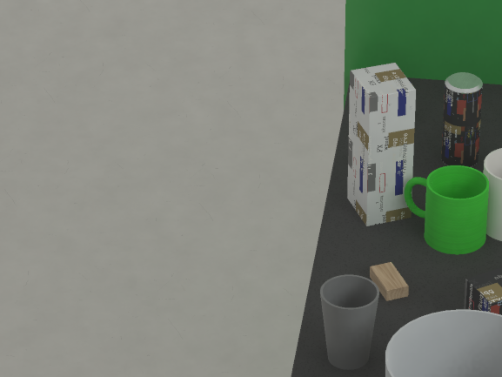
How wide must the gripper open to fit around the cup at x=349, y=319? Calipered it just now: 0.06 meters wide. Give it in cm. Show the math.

Real size = 6.0 cm (your figure)
There's nothing to calculate: the width is 6.0 cm.
